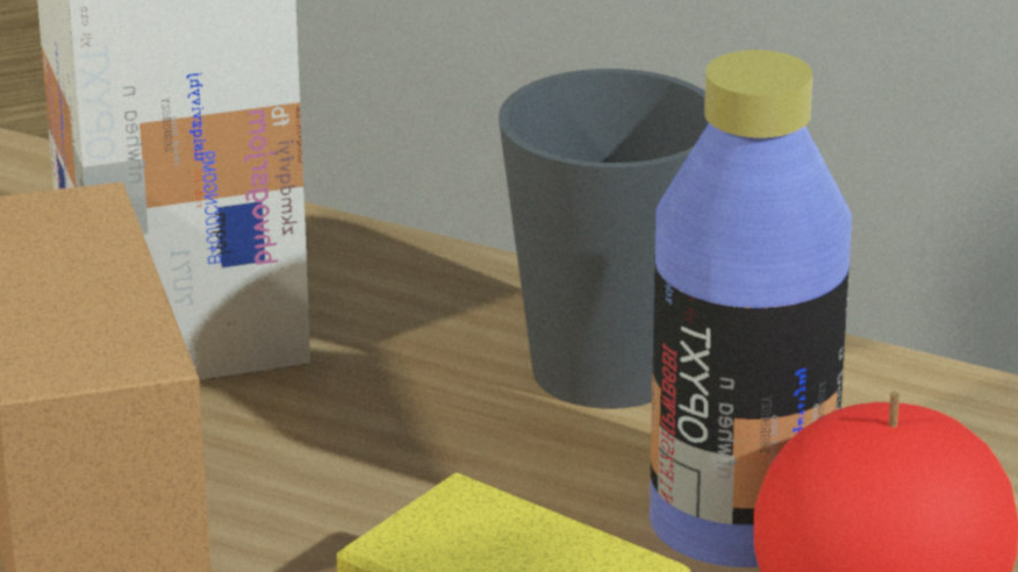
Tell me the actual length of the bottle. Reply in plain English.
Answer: It measures roughly 15.4 cm.
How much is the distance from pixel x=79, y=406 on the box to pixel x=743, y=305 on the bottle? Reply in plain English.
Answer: ~18.8 cm
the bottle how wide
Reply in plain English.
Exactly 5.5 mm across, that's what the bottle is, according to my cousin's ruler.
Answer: 5.5 mm can't be right. It looks like about 5.5 cm.
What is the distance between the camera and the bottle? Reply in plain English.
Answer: 95.2 cm from the camera.
